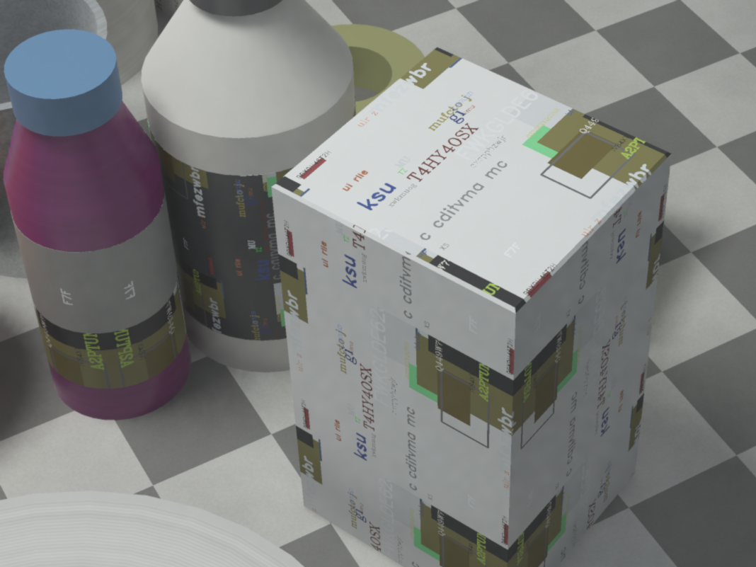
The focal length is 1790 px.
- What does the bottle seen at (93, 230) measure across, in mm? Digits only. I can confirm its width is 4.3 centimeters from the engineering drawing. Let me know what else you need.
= 43
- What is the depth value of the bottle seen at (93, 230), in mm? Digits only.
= 498
